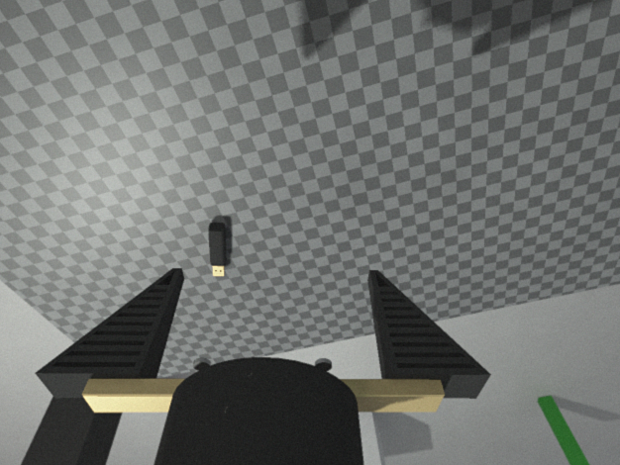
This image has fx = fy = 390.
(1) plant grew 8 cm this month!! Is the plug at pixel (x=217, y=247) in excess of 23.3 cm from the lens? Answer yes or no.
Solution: yes
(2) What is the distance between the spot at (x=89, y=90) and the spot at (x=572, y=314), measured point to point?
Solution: The straight-line distance between the spot at (x=89, y=90) and the spot at (x=572, y=314) is 200.2 cm.
